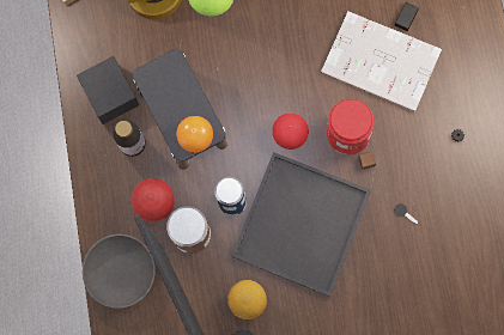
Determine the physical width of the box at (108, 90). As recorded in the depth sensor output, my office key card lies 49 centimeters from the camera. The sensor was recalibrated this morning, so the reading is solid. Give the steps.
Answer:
Distance from the camera ≈ 253.3 cm
Opposite edges: (89, 100), (126, 80)
Size in the image = √((126 − 89)² + (100 − 80)²) = 42 px
Focal length ≈ 1310 px
Actual size = distance from the camera × size in the image ÷ focal length = 253.3 × 42 ÷ 1310 = 8.1 cm
